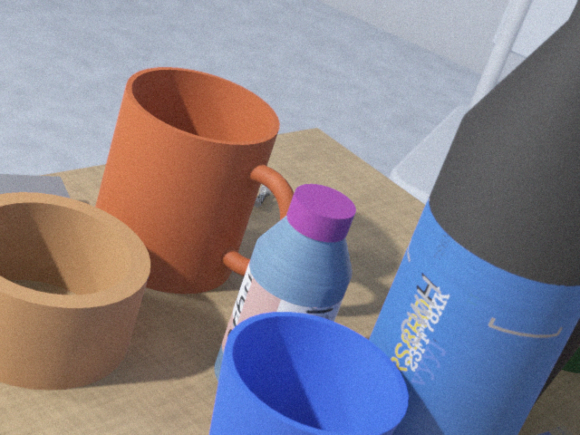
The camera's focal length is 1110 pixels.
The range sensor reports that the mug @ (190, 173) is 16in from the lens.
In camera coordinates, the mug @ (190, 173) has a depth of 16in.
